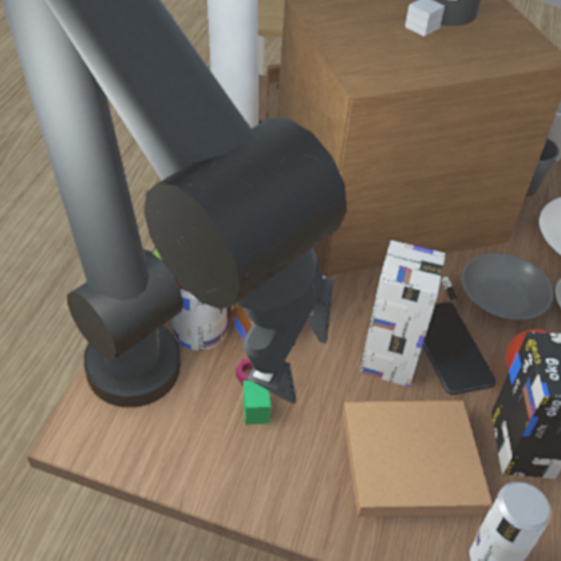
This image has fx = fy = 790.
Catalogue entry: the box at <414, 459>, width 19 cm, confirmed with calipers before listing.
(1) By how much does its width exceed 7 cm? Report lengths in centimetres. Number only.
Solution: 12
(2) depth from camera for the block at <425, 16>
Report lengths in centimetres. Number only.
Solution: 127
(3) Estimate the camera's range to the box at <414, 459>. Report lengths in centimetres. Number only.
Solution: 114
